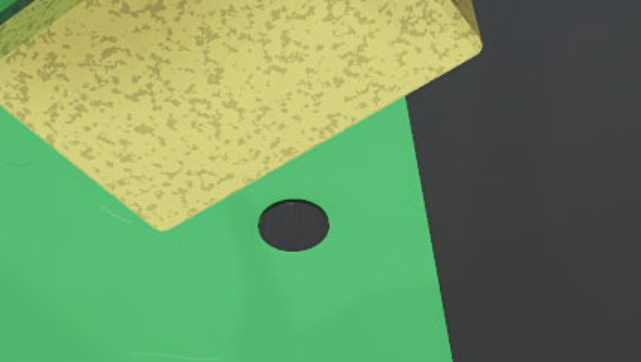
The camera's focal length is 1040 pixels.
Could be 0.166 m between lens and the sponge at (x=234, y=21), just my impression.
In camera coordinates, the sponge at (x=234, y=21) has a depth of 0.221 m.
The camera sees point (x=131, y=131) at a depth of 0.241 m.
